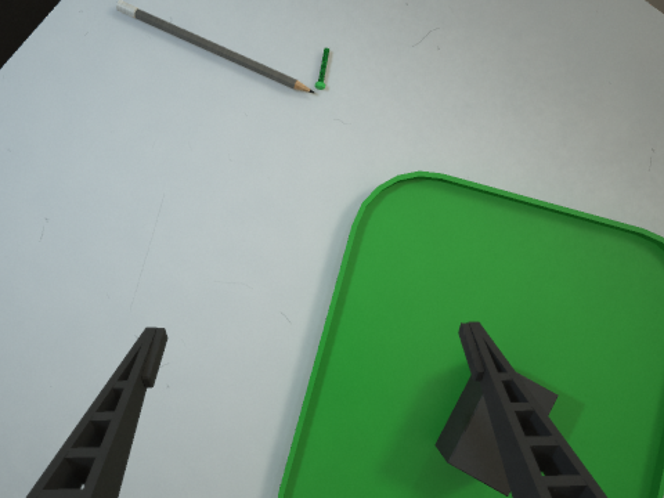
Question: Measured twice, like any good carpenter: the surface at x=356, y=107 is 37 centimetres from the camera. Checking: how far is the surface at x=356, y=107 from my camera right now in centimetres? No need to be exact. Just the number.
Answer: 37

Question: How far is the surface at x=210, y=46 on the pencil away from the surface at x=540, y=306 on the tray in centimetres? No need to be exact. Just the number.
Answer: 31

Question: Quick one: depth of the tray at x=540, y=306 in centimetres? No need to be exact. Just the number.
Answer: 36

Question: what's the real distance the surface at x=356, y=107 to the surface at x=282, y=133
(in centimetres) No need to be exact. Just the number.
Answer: 6

